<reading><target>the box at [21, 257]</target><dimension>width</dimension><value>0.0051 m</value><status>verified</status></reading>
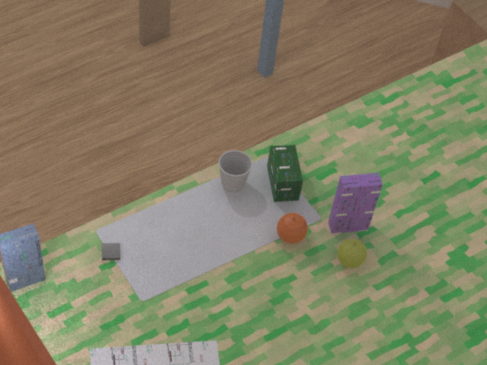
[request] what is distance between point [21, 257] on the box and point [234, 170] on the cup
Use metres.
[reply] 0.64 m
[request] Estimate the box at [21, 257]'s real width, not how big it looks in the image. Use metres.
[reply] Roughly 0.09 m. The 0.0051 m figure must have the wrong number or unit.
